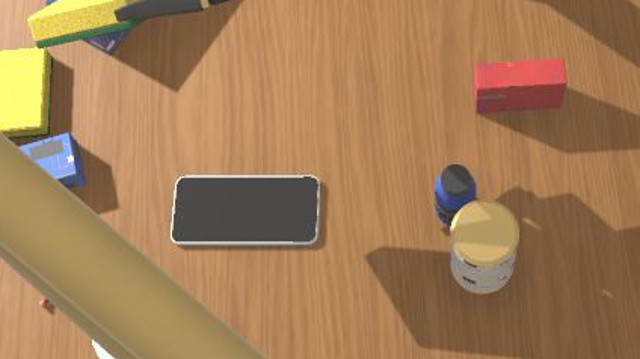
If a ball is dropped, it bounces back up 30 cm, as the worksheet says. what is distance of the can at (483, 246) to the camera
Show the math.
Actual size ≈ 6.3 cm
Edges: (450, 246), (516, 246)
Size in the image = 516 − 450 = 66 px
Focal length ≈ 1180 px
Depth = focal length × actual size / size in the image = 1180 × 6.3 / 66 = 112.6 cm
